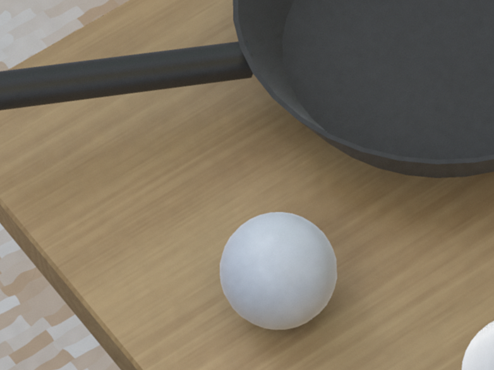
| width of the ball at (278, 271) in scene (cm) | 6 |
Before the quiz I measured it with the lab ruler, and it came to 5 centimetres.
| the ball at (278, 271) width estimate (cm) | 5 |
